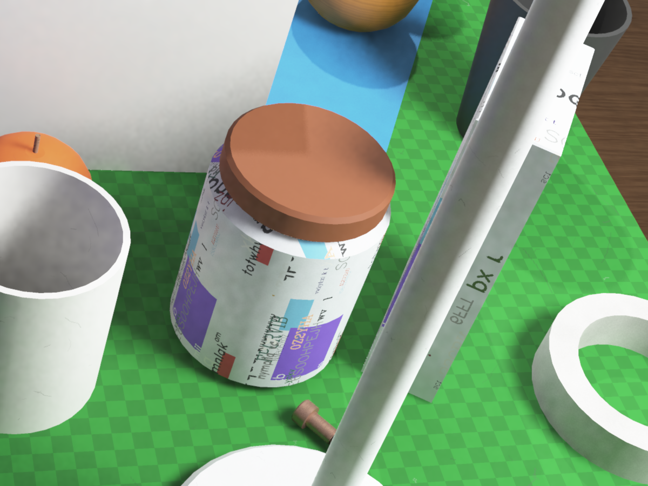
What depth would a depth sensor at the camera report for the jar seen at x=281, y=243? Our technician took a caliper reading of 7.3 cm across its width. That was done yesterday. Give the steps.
Real size: about 7.3 cm (from the question)
Edge pixels: (196, 209), (364, 281)
Size in pixels = sqrt((364 - 196)^2 + (281 - 209)^2) = 183 px
Focal length: about 1340 px
Depth = focal length * real size / size in pixels = 1340 * 7.3 / 183 = 53.5 cm
